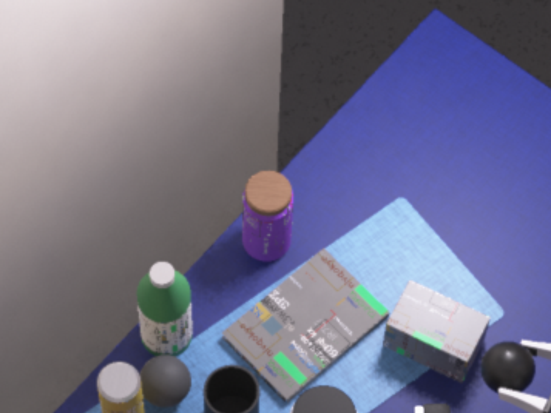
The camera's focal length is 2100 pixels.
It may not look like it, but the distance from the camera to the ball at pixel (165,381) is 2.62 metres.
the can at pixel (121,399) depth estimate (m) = 2.54
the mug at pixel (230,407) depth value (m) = 2.67
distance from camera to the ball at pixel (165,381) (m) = 2.62
